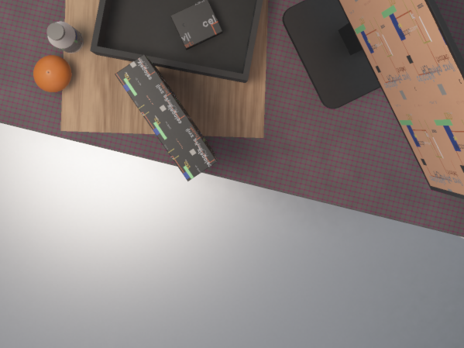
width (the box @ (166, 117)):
5.7 centimetres
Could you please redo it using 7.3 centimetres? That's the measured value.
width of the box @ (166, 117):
7.3 centimetres
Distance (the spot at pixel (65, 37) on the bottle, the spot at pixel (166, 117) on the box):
37.5 centimetres
